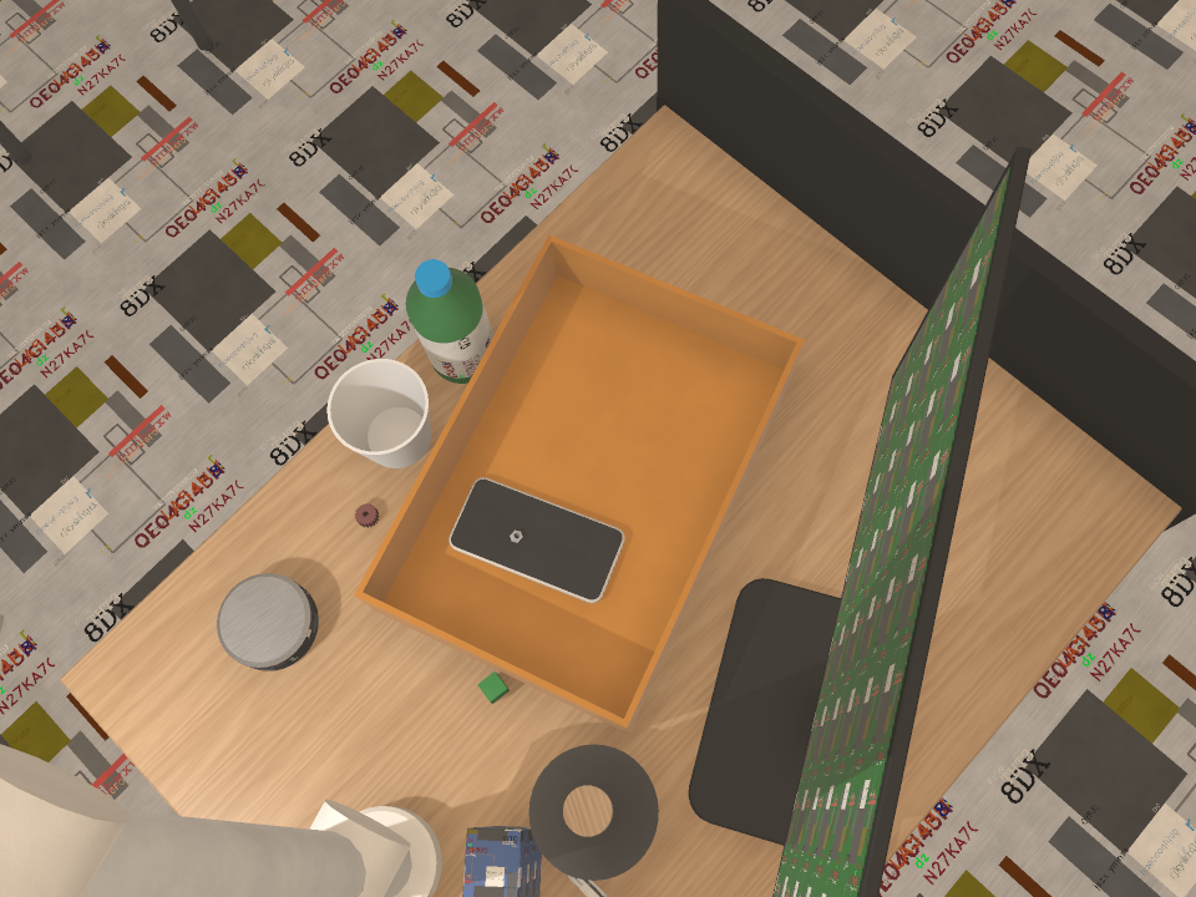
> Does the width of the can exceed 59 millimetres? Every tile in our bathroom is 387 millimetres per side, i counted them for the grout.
Yes.
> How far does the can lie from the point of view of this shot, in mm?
1029 millimetres.
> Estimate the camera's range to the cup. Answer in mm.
1118 millimetres.
